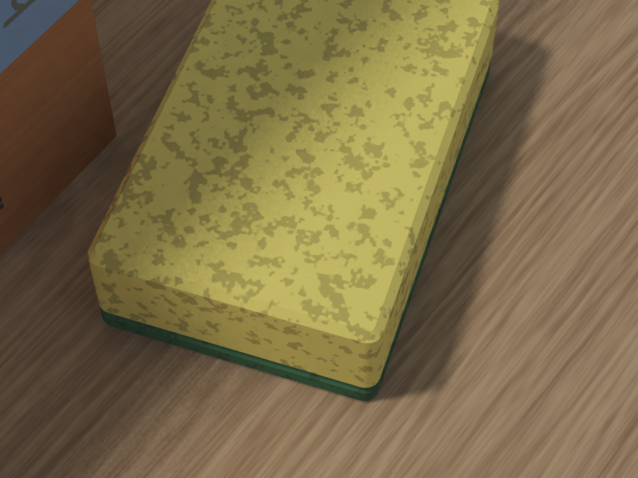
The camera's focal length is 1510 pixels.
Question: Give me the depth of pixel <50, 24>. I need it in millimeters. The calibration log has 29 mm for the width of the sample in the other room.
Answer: 359 mm

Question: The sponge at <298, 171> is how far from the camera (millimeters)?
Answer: 370 mm

